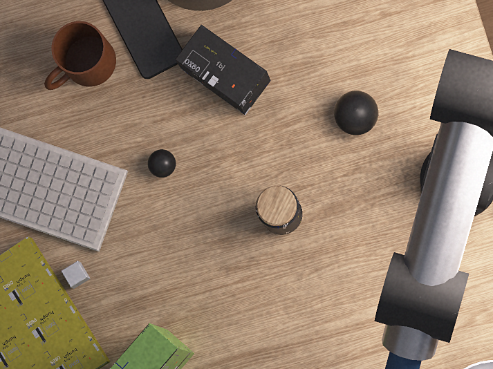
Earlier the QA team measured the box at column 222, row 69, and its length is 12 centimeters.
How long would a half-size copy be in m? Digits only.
0.06
